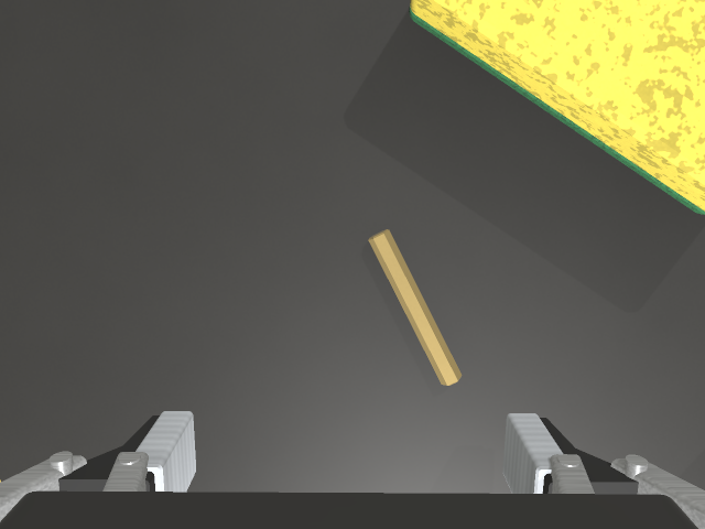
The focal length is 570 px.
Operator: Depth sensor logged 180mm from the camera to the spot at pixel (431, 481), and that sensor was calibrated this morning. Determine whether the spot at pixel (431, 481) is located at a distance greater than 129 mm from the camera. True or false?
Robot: true
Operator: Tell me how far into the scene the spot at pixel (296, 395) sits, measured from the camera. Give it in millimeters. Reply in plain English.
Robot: Depth: 178 mm.
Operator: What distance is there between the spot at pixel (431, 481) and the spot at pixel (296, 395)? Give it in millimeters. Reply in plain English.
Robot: It comes to 50 mm.
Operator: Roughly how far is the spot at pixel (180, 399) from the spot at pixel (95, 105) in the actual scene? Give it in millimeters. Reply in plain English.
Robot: It comes to 92 mm.
